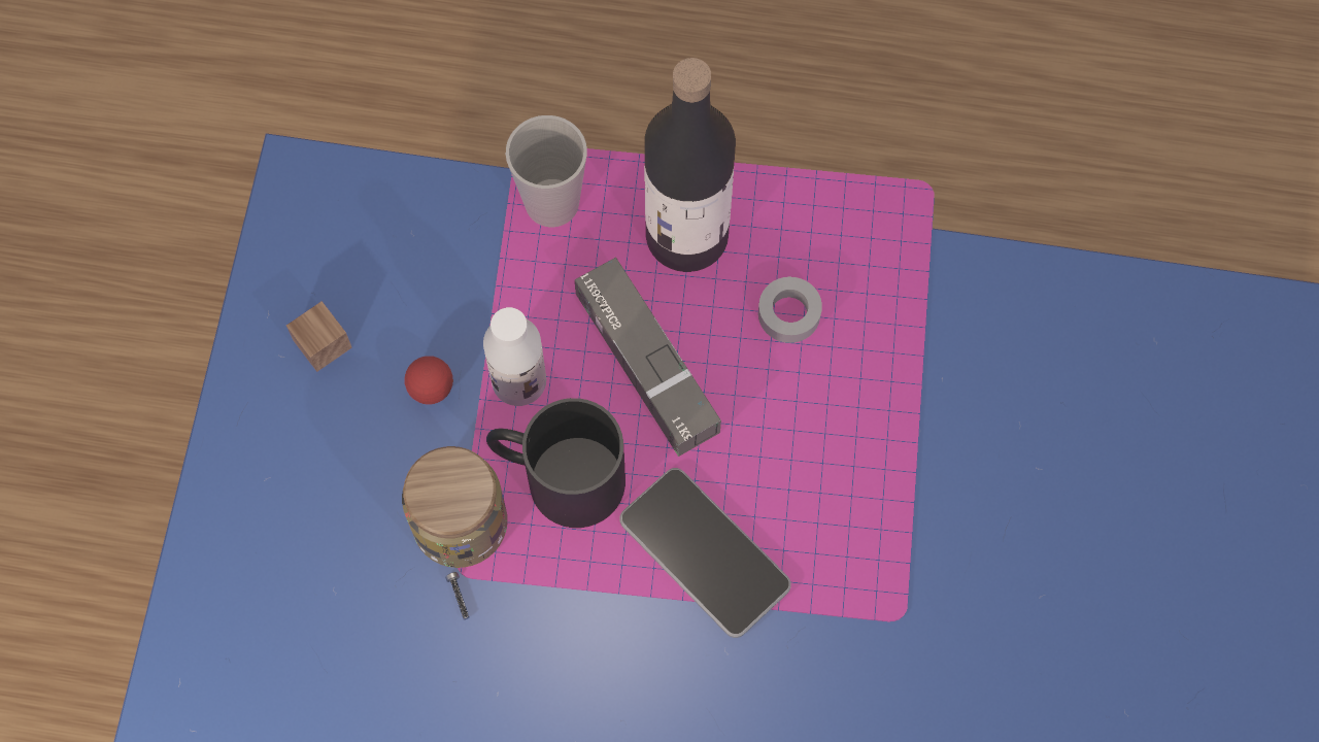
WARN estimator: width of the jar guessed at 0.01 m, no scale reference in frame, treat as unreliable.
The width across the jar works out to 0.08 m.
